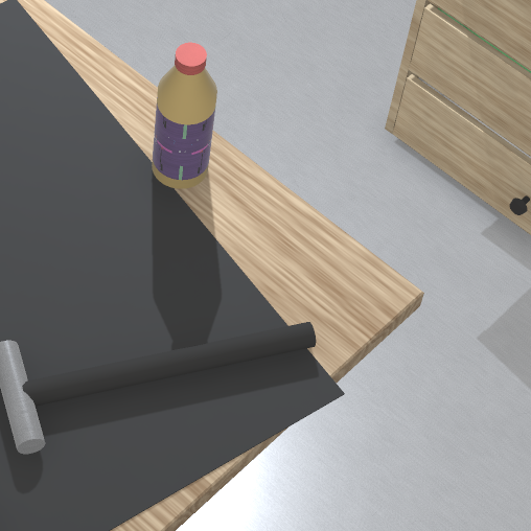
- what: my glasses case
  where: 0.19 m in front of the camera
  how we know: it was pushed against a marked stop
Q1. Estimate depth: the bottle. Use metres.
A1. The camera is 1.74 m from the bottle.

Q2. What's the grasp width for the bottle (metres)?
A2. 0.06 m, roughly.

